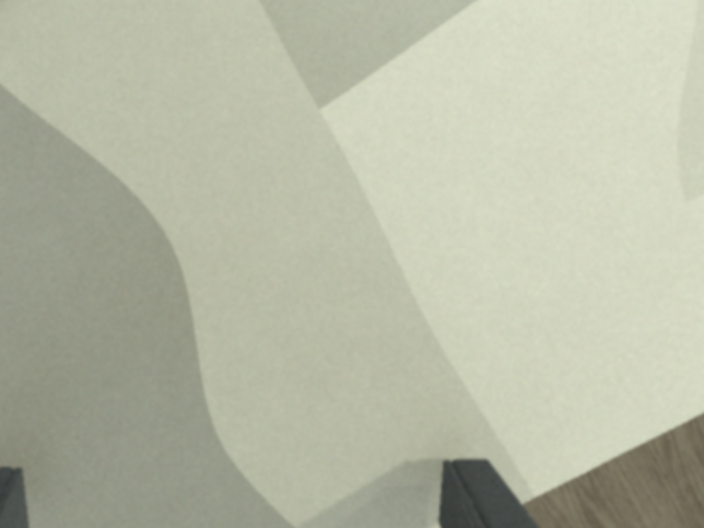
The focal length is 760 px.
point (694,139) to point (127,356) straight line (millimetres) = 122
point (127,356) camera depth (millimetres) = 158
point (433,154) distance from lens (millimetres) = 155
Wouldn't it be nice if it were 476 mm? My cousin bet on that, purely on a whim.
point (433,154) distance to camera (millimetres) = 155
